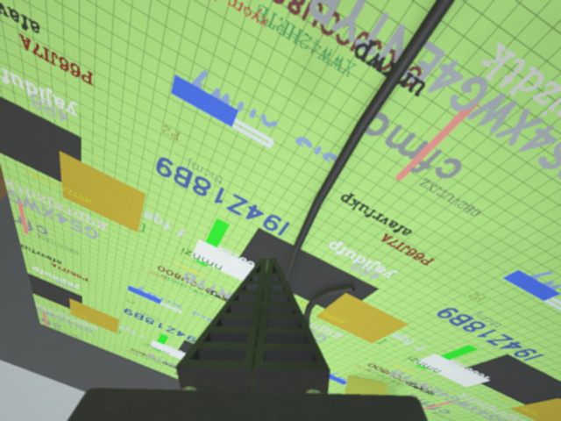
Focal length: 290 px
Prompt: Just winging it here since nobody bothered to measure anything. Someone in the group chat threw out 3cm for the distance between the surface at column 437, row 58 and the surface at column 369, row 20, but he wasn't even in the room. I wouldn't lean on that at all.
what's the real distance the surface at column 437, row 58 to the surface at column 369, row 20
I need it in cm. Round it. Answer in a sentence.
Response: The direct distance between the surface at column 437, row 58 and the surface at column 369, row 20 works out to 4cm.

